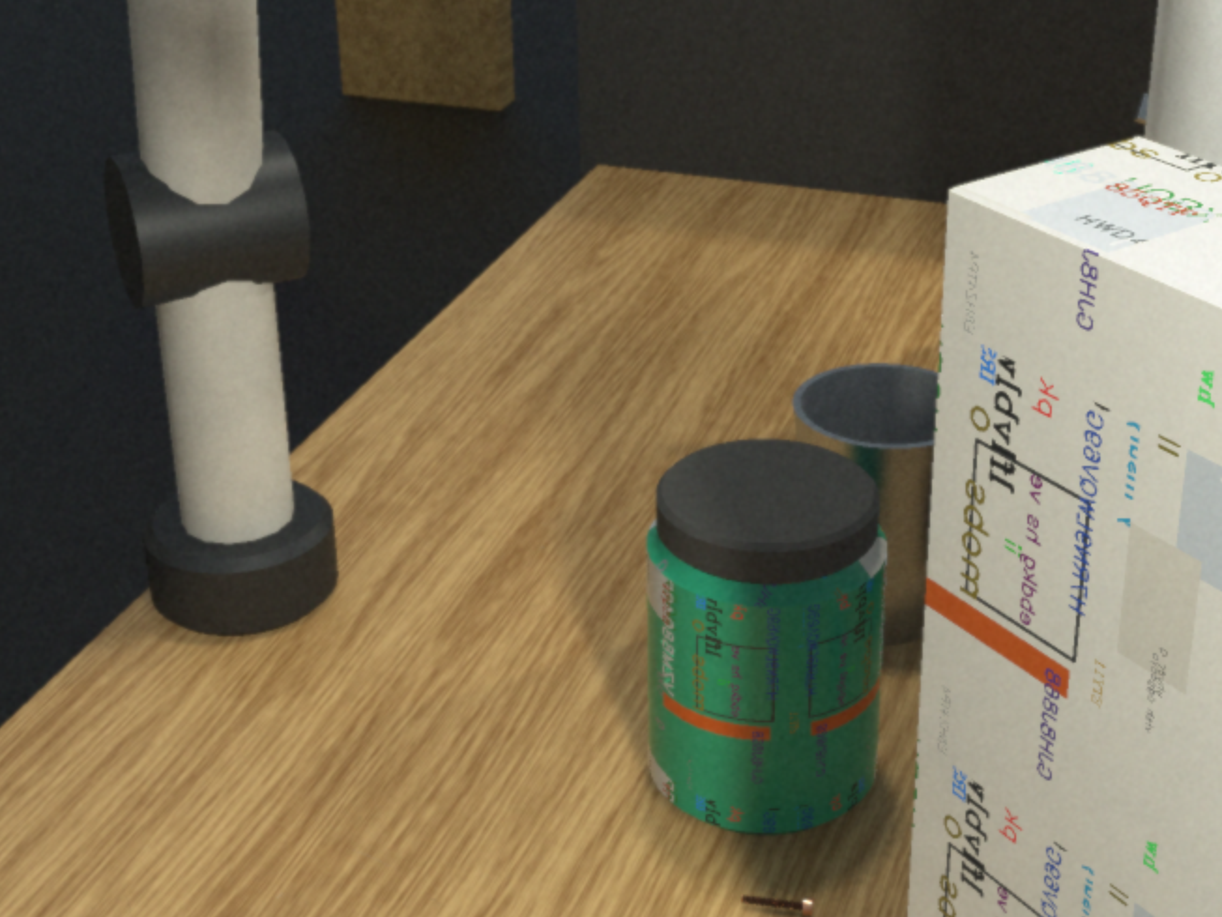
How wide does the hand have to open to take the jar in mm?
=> 76 millimetres
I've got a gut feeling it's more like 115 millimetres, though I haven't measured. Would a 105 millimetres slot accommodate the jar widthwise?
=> yes
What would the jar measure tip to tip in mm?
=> 130 millimetres
